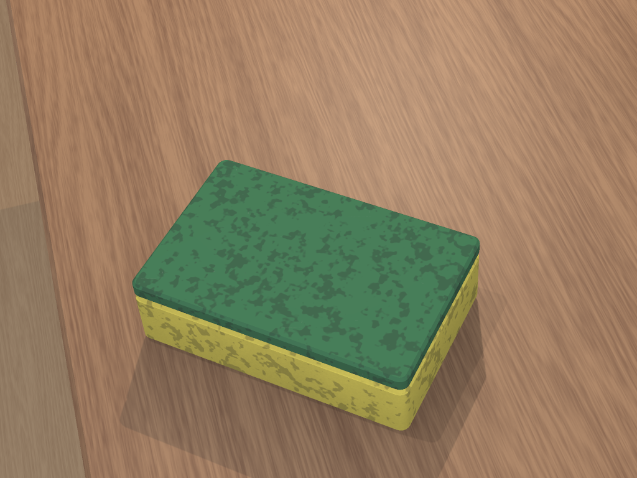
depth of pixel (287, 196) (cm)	45.1
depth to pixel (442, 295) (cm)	41.8
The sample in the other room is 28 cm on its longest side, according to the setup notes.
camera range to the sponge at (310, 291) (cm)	42.2
